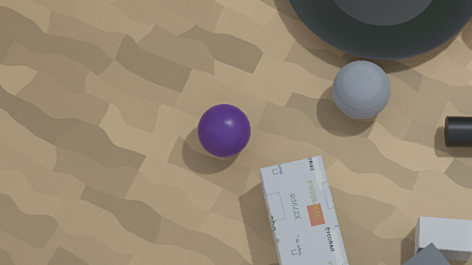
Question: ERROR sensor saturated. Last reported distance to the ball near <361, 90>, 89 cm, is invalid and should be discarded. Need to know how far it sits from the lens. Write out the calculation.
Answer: Real span ≈ 4.6 cm
Edge pixels: (341, 69), (382, 110)
Span in the image = √((382 - 341)² + (110 - 69)²) = 58 px
Focal length ≈ 1120 px
Depth = focal length · real span / span in the image = 1120 · 4.6 / 58 = 88.8 cm
